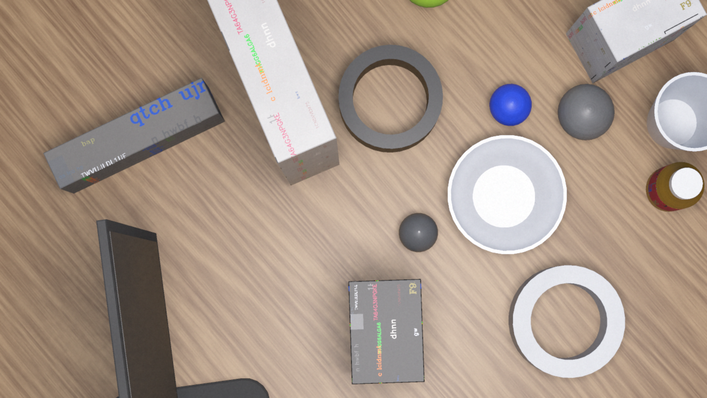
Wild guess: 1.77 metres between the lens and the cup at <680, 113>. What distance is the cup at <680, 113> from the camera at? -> 1.71 metres
